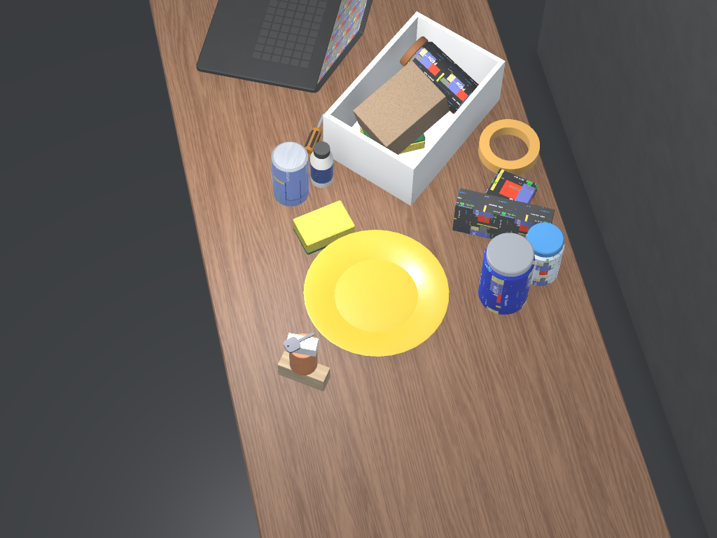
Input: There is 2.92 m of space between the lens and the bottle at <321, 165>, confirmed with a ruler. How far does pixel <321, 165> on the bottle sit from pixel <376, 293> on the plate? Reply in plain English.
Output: The straight-line distance between pixel <376, 293> on the plate and pixel <321, 165> on the bottle is 0.26 m.
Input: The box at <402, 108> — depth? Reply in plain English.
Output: The z-distance from the camera to the box at <402, 108> is 2.92 m.
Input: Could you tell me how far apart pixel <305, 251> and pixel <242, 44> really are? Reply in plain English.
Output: Pixel <305, 251> and pixel <242, 44> are 0.48 m apart.
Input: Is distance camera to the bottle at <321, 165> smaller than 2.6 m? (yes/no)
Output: No
